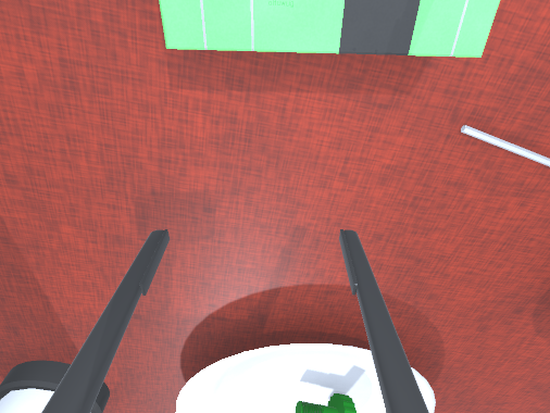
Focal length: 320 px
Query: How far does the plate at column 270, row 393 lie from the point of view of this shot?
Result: 31.1 cm
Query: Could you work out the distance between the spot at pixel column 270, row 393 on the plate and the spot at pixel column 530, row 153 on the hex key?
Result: 28.7 cm
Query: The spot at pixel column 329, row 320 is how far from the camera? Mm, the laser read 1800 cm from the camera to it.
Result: It looks closer to 25.4 cm, so I'd double-check that 1800 cm.
